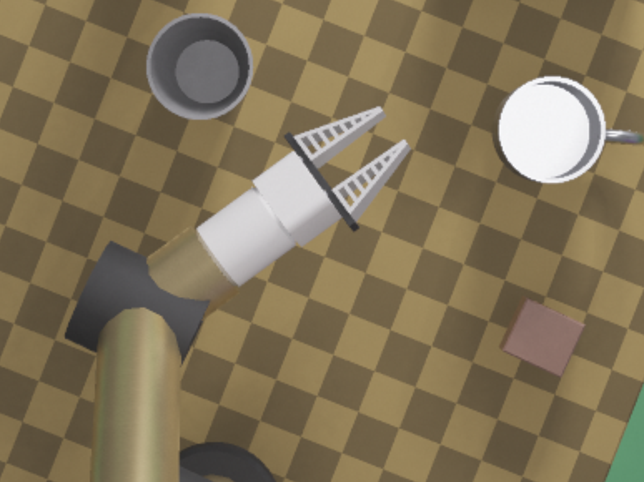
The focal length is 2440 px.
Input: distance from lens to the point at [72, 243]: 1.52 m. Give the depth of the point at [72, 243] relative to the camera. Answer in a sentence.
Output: The distance from the camera to the point at [72, 243] is 1.52 m.
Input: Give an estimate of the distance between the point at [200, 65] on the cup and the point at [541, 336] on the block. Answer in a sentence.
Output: The segment joining the point at [200, 65] on the cup and the point at [541, 336] on the block has a length of 0.27 m.
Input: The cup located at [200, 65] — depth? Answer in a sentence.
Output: Relative to the camera, the cup located at [200, 65] sits at a depth of 1.51 m.
